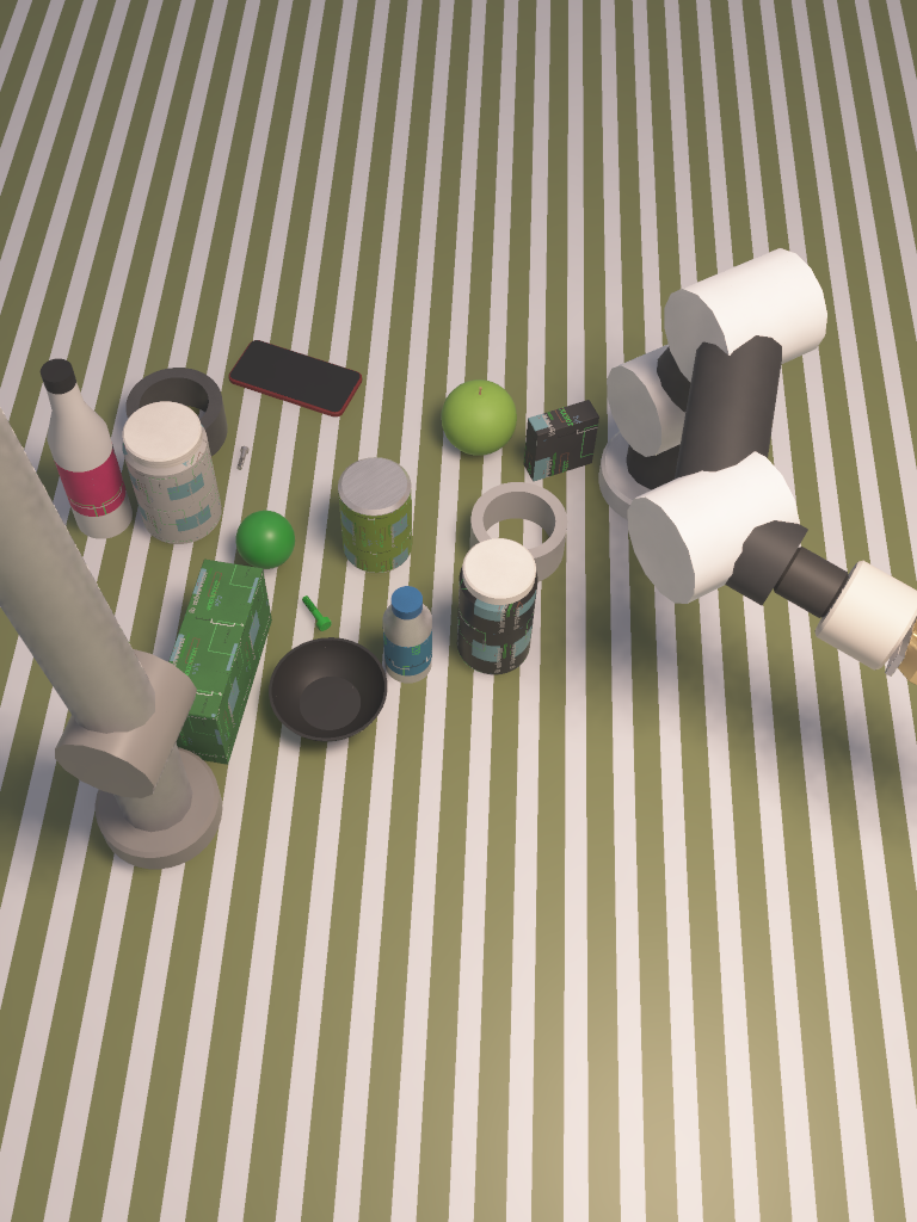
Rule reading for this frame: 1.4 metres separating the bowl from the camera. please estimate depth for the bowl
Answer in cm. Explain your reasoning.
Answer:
Distance from the camera = 140.0 cm, as given
So the depth is 140.0 cm.
